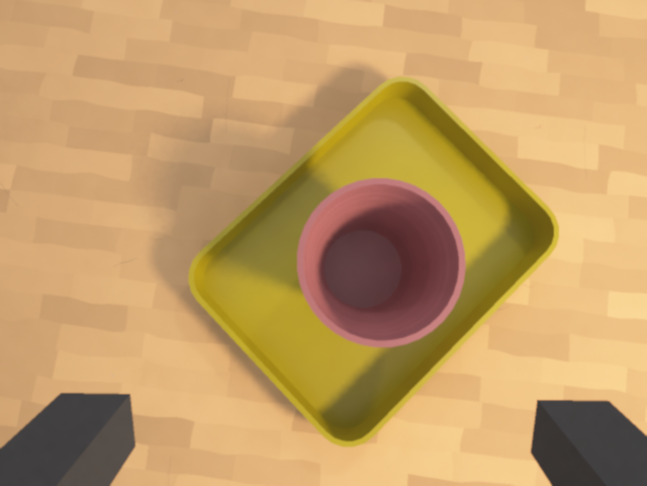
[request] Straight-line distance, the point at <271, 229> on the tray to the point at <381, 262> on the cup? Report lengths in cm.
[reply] 7.3
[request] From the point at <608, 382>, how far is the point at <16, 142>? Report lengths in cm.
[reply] 41
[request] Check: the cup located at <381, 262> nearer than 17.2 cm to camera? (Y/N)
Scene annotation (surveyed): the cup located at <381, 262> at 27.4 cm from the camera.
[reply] N
